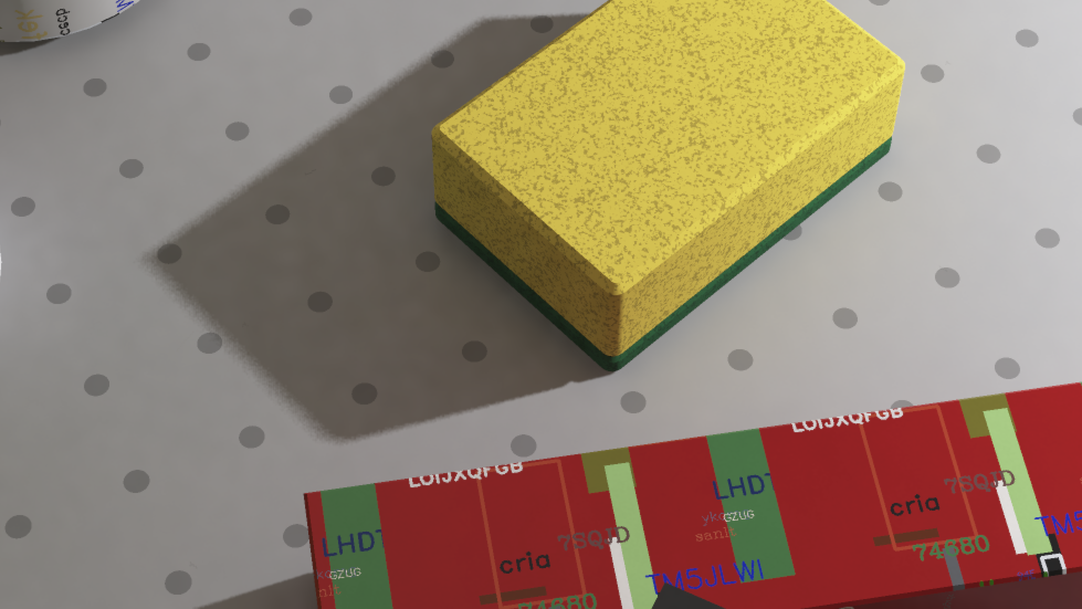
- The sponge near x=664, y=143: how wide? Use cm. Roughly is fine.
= 7
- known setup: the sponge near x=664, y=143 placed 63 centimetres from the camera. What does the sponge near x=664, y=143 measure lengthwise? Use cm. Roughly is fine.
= 11
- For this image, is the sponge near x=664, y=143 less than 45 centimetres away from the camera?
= No
